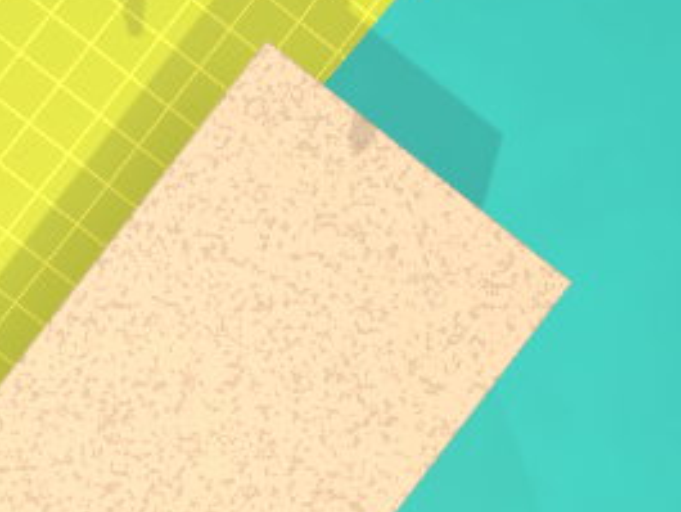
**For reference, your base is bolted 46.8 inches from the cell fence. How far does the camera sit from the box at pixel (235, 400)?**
Around 10.3 inches

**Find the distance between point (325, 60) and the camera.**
Around 14.6 inches

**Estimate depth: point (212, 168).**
Around 10.3 inches

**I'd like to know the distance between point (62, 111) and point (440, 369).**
Around 7.6 inches

